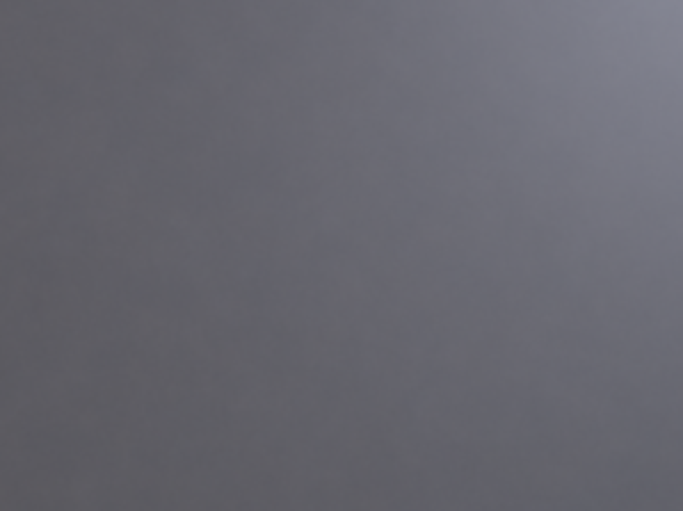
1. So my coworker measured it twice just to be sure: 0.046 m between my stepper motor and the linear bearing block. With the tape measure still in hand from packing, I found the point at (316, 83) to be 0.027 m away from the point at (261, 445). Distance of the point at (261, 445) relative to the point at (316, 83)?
0.027 m
